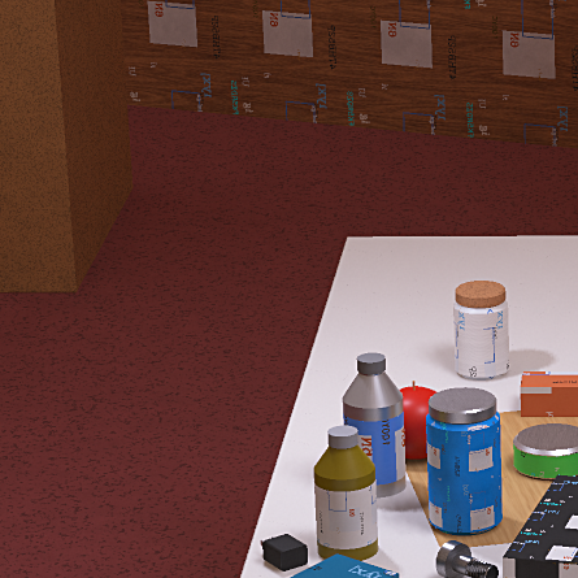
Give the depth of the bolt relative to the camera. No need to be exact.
approximately 10ft
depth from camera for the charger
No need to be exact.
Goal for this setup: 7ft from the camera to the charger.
approximately 10ft
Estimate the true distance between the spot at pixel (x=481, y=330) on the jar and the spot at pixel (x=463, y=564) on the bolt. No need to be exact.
approximately 2ft
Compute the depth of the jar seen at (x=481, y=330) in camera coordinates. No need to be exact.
approximately 12ft
